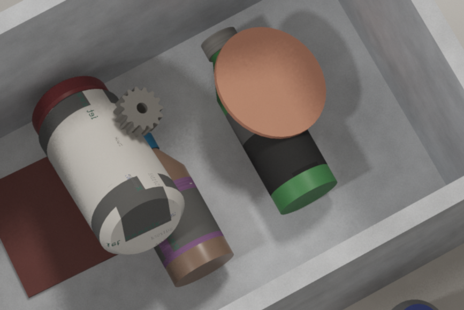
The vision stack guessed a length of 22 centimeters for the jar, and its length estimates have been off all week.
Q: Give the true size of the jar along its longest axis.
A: 14 centimeters.
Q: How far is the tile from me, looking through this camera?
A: 141 centimeters.
